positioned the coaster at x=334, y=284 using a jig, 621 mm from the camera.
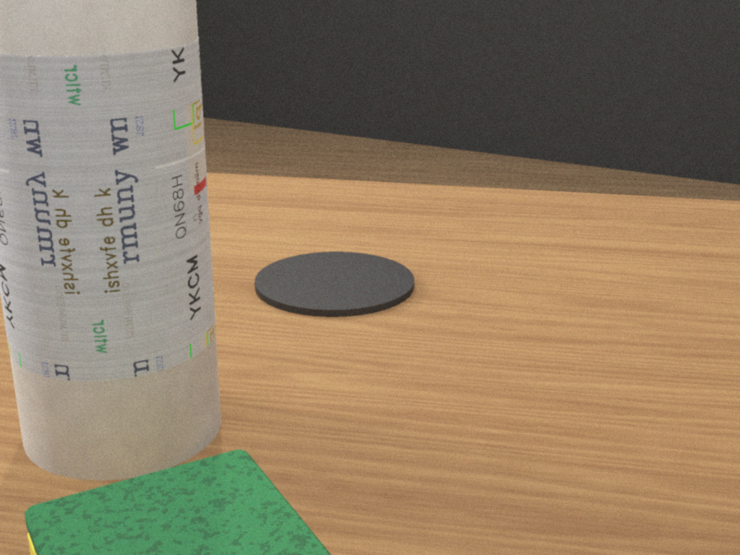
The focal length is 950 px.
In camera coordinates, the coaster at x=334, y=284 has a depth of 621 mm.
